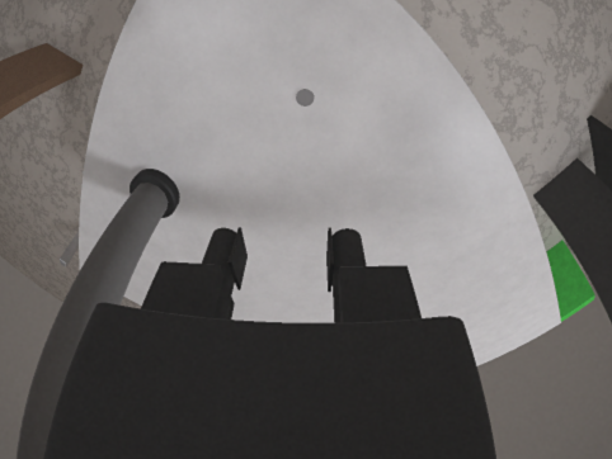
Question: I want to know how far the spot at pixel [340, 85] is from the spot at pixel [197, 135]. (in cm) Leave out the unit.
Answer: 19.9

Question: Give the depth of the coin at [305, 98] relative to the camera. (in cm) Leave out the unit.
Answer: 29.3

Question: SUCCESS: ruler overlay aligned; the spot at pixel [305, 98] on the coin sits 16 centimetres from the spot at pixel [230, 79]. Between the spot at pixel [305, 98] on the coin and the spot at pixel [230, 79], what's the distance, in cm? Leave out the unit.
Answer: 16

